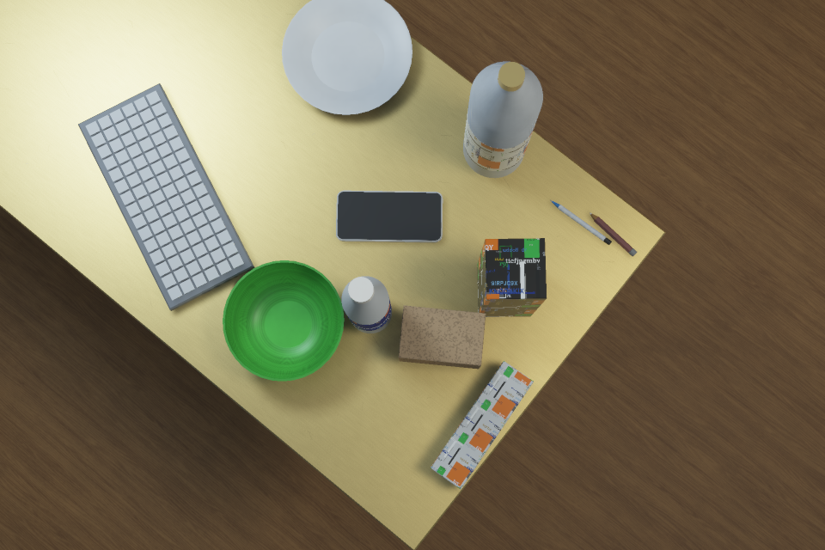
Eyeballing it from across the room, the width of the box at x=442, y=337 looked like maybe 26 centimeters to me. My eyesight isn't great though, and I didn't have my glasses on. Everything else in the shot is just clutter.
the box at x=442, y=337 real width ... 7 centimeters.
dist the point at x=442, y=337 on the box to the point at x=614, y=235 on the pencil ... 29 centimeters.
